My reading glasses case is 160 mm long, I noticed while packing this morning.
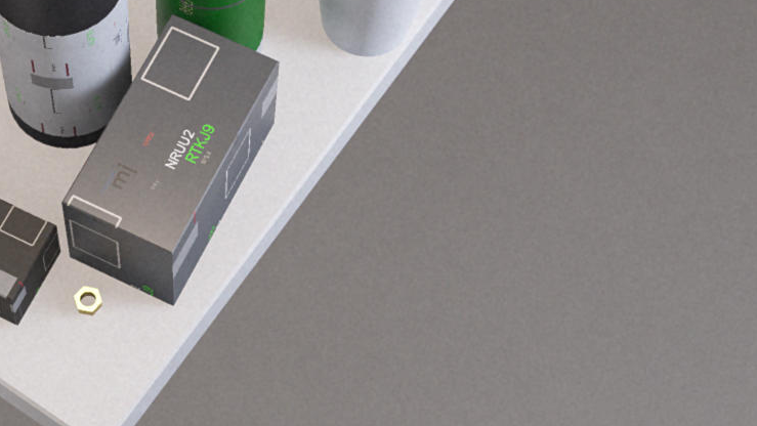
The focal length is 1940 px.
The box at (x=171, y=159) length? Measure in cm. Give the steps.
Distance ≈ 101.2 cm
Edges: (107, 273), (234, 42)
Apparent size = sqrt((234 - 107)^2 + (273 - 42)^2) = 264 px
Actual size = distance * apparent size / focal length = 101.2 * 264 / 1940 = 13.8 cm
